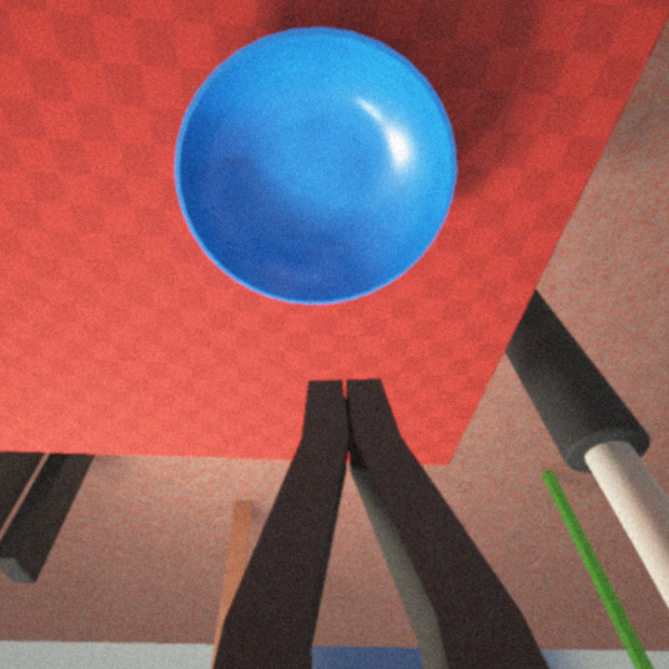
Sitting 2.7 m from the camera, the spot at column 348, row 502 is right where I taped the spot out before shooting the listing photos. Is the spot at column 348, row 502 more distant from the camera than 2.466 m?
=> Yes
